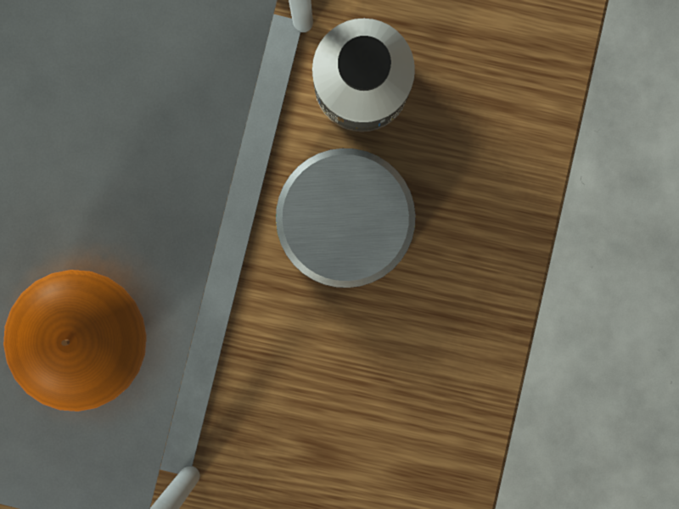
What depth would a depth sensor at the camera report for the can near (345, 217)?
1.31 m
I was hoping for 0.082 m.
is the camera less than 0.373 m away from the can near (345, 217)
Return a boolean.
False
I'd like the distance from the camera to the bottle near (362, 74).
1.208 m
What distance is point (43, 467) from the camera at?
1.019 m
